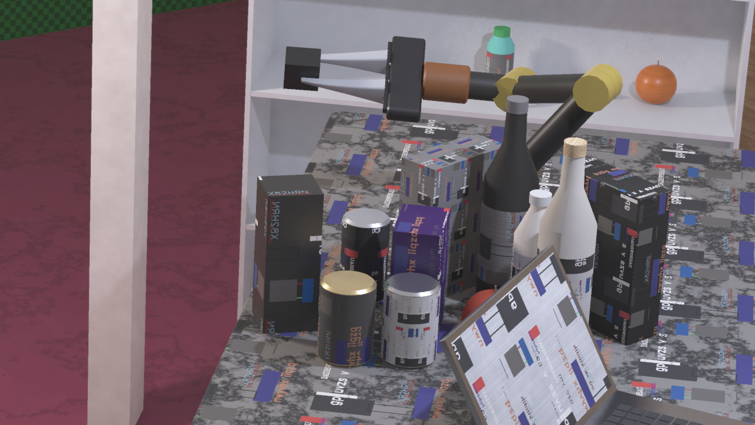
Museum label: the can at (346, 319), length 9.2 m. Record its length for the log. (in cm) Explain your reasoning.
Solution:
9.2 m can't be right, so I'll go by the picture.
Depth ≈ 351.2 cm
Edges: (344, 367), (349, 271)
Size in pixels = sqrt((349 - 344)^2 + (367 - 271)^2) = 96 px
Focal length ≈ 2670 px
True size = depth * size in pixels / focal length = 351.2 * 96 / 2670 = 12.6 cm
